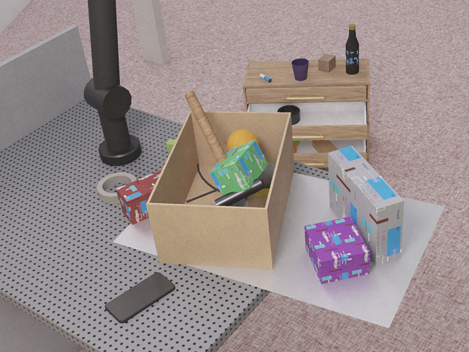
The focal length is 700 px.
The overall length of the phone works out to 0.14 m.
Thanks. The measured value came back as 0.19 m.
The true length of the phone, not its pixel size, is 0.19 m.
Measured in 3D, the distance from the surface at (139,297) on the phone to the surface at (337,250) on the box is 0.57 m.
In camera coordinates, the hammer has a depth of 2.06 m.
